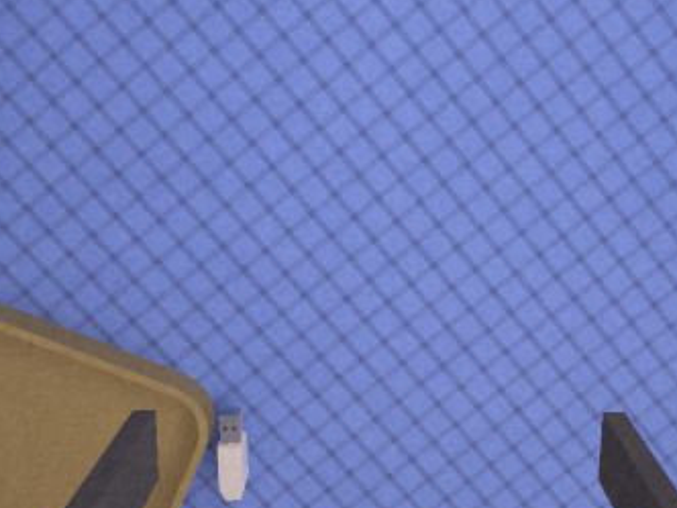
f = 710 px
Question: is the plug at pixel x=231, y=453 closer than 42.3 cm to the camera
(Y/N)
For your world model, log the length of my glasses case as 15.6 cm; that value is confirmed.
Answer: Y.

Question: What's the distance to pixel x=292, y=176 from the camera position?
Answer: Approx. 28 cm.

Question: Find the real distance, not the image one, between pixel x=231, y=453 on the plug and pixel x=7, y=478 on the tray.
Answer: Approx. 9.4 cm.

